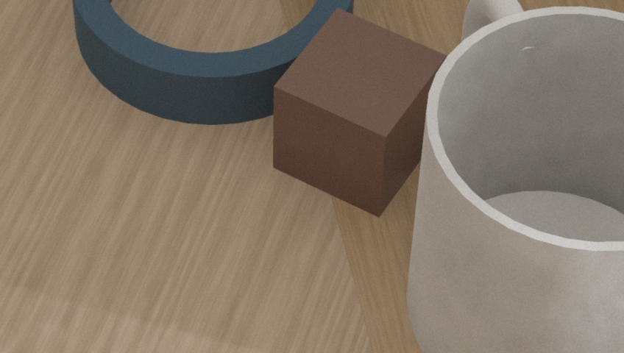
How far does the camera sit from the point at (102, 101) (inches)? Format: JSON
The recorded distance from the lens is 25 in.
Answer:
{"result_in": 25}
